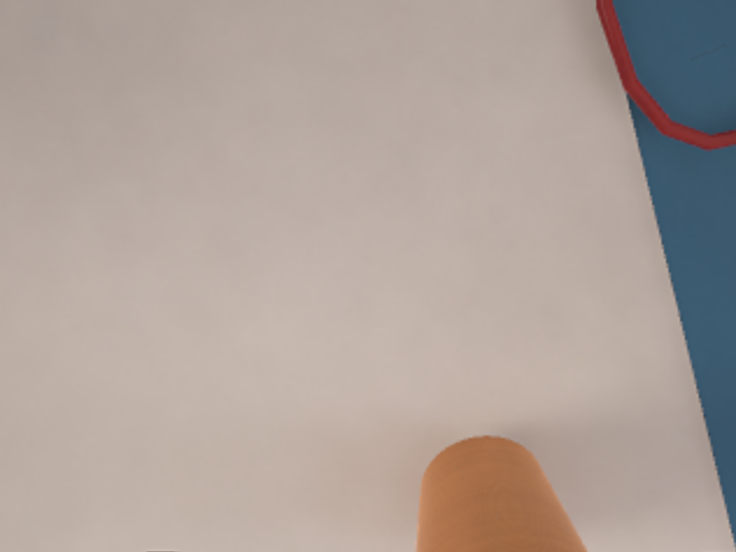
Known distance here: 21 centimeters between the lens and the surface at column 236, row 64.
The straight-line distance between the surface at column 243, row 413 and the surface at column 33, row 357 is 6.8 centimeters.
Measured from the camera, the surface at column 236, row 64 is 21 centimeters away.
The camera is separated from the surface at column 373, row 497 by 25.3 centimeters.
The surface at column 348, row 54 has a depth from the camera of 20.8 centimeters.
